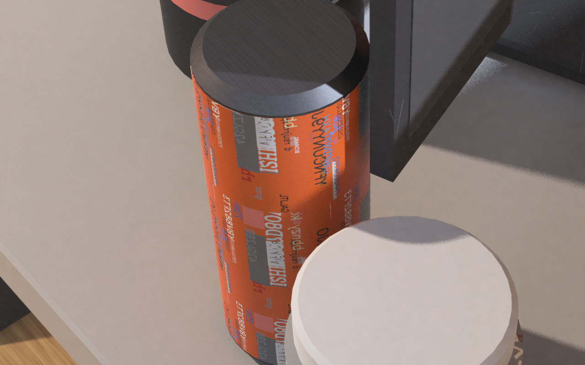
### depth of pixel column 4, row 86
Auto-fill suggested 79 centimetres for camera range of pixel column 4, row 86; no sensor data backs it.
58.3 centimetres.

